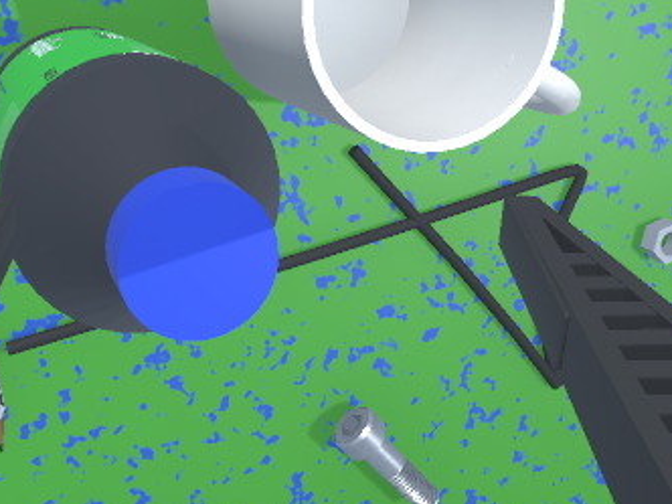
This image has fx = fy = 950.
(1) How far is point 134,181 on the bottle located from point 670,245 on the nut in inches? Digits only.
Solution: 11.8
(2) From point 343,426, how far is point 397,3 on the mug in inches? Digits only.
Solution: 6.4
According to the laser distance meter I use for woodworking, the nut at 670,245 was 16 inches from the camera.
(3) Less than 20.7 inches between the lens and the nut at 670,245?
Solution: yes
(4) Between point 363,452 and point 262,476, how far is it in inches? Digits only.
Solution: 1.6
